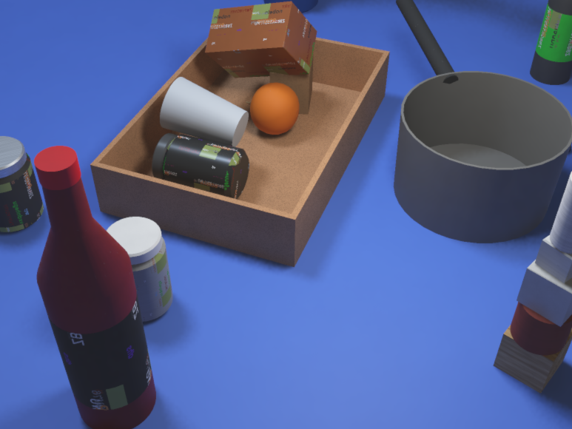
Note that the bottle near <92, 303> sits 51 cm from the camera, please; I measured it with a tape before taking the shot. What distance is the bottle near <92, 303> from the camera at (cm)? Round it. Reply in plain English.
51 cm, going by the figure you gave.
